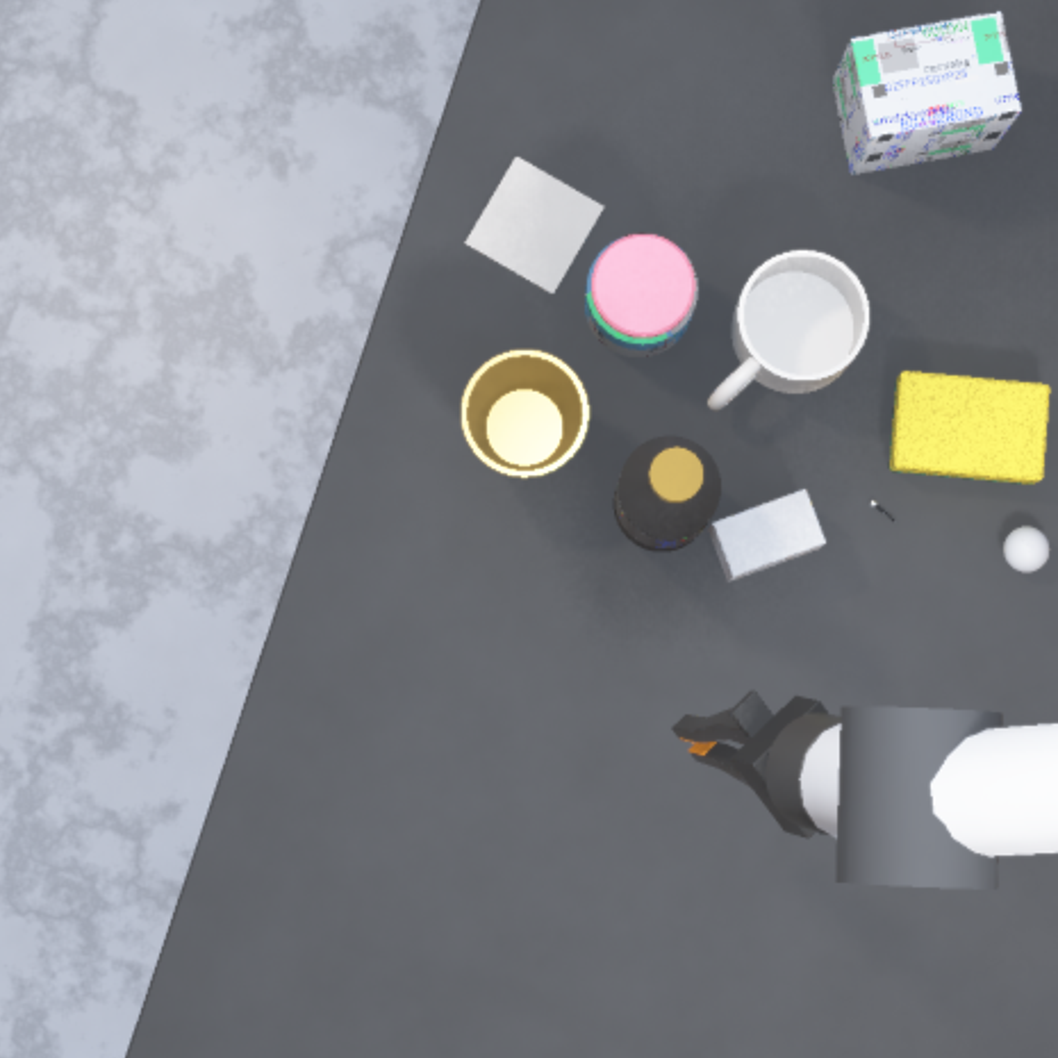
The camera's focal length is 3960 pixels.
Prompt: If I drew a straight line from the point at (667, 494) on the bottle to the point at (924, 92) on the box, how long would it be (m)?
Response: 0.3

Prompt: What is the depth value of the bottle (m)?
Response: 2.22

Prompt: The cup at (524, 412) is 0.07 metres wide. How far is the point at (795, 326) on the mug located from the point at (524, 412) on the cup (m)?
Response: 0.17

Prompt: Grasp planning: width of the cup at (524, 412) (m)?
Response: 0.07

